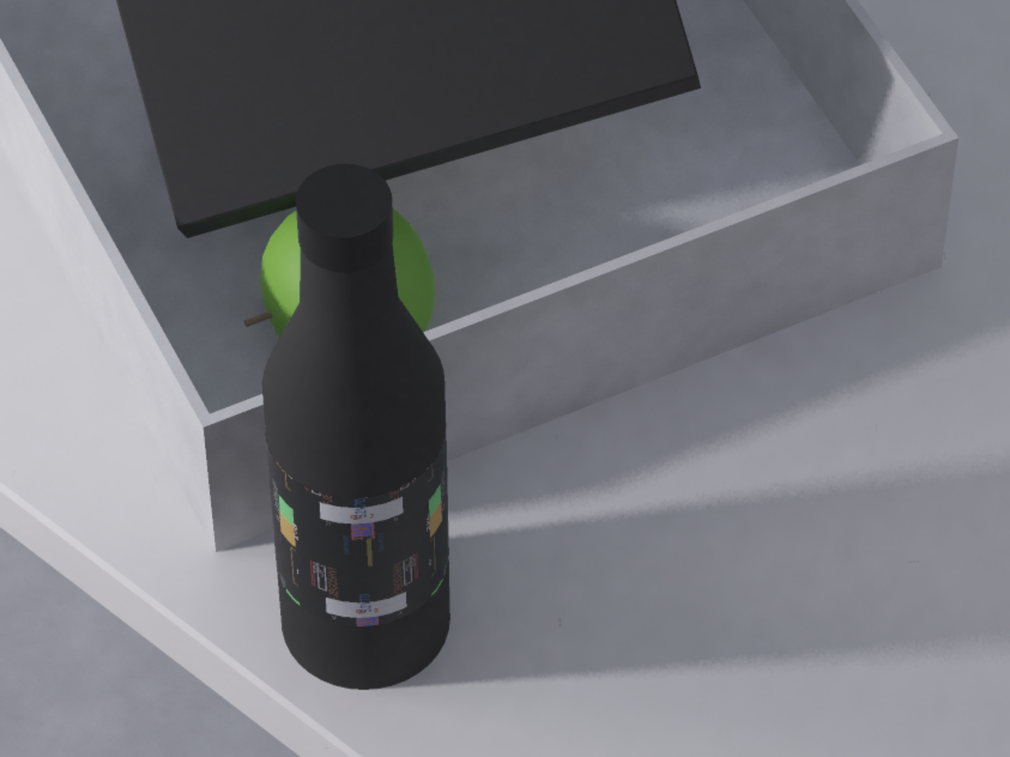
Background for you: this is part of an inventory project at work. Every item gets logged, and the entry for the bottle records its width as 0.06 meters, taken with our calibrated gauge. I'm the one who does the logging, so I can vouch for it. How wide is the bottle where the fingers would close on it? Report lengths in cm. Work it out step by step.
Actual size = 6.0 cm (given)
Answer: 6.0 cm
